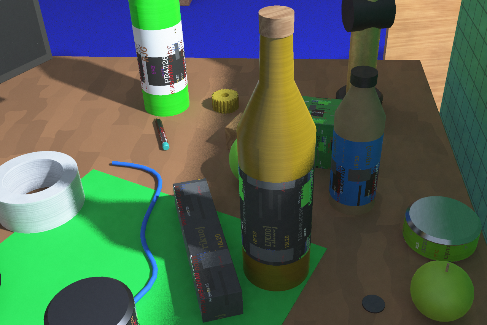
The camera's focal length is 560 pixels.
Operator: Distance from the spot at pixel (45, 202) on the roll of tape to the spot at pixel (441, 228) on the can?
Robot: roughly 0.469 m
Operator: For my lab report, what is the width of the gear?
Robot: roughly 0.043 m
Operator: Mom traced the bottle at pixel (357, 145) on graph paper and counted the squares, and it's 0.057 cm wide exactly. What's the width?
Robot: I think there's been a mix-up: it looks like 0.057 m, not 0.057 cm.
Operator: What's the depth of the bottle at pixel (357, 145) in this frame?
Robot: roughly 0.654 m
